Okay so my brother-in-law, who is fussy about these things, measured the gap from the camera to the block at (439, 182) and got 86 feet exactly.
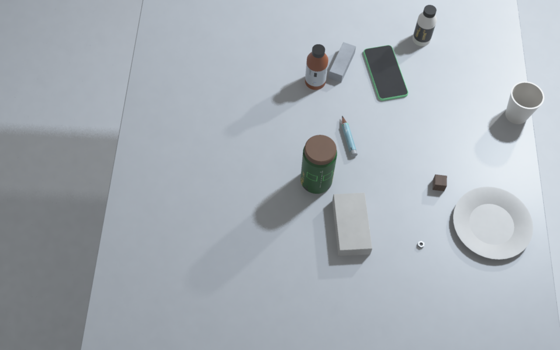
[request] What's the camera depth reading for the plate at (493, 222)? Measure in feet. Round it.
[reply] around 5 feet
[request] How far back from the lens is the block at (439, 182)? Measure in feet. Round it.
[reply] I think there's been a mix-up: it looks like 5 feet, not 86 feet.
